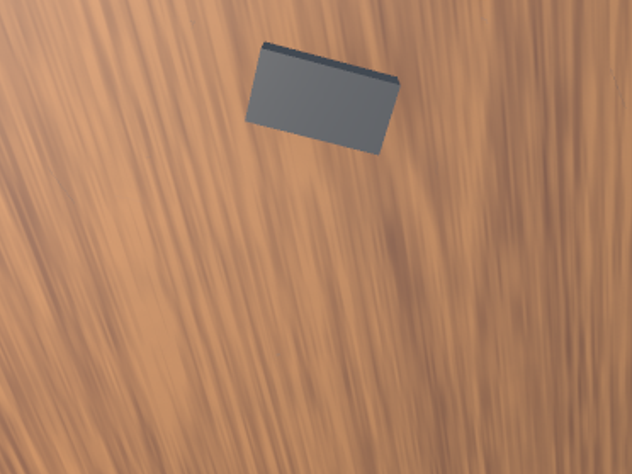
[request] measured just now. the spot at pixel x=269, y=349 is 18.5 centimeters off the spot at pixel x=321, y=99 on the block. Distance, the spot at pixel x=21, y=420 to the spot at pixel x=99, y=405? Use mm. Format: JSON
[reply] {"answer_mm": 61}
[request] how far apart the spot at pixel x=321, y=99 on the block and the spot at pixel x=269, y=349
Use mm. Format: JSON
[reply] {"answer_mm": 185}
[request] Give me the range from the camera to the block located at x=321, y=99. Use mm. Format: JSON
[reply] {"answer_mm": 380}
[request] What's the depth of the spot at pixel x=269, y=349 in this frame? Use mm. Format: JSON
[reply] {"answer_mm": 477}
